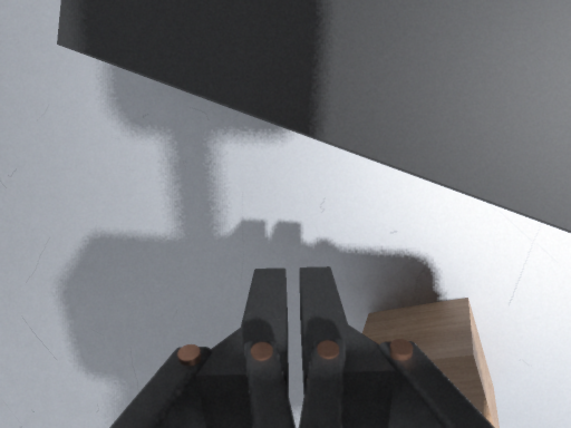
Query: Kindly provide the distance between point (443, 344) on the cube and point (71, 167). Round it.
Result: 0.17 metres.
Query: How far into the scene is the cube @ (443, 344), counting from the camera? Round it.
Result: 0.14 metres.
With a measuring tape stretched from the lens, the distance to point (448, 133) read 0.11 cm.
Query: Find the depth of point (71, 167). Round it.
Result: 0.2 metres.
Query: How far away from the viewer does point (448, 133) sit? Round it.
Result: Roughly 0.11 metres. The 0.11 cm figure must have the wrong number or unit.
